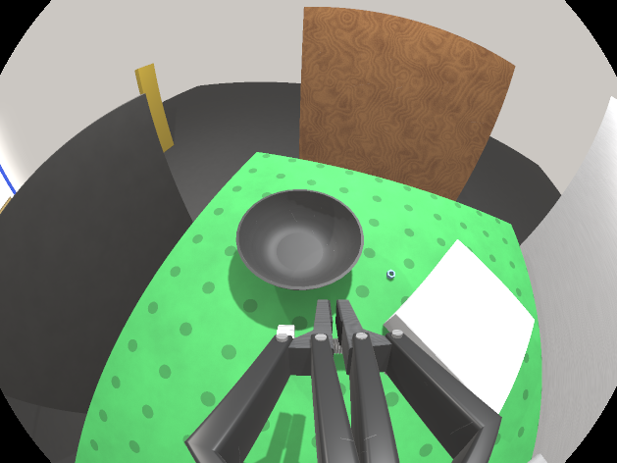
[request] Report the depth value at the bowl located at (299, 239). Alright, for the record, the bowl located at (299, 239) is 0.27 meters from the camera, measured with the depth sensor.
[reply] 0.27 meters
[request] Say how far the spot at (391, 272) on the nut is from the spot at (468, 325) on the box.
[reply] 0.113 meters
